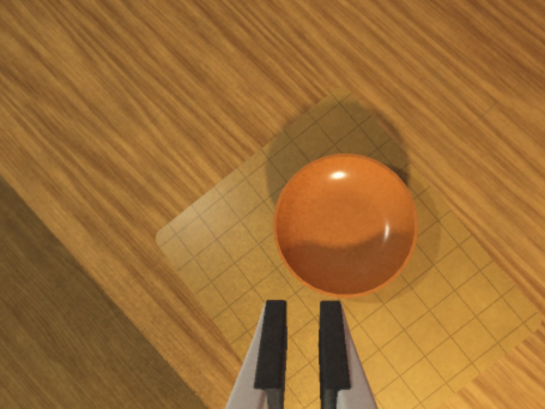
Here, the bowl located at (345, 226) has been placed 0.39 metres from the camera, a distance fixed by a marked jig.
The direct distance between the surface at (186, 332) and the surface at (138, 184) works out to 0.187 metres.
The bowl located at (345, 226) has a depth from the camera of 0.39 metres.
